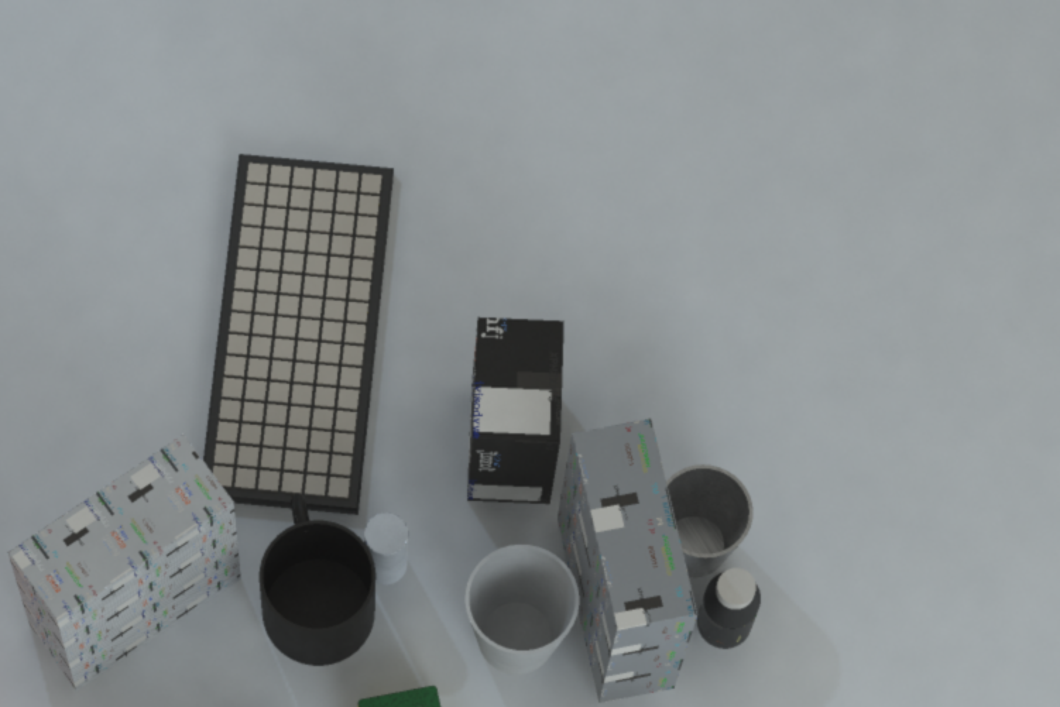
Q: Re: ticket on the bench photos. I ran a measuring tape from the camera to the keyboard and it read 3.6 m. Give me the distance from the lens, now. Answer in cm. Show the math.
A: Distance from the camera = 360.0 cm, as given
Answer: 360.0 cm
